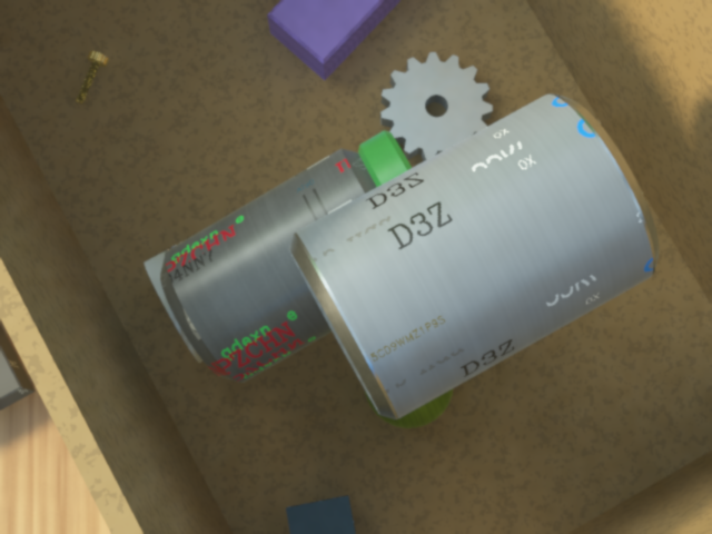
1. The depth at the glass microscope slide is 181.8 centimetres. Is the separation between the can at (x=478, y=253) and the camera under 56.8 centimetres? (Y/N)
Y.
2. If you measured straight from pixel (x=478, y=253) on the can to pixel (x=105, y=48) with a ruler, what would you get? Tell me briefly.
Between pixel (x=478, y=253) on the can and pixel (x=105, y=48), the distance is 27.8 centimetres.
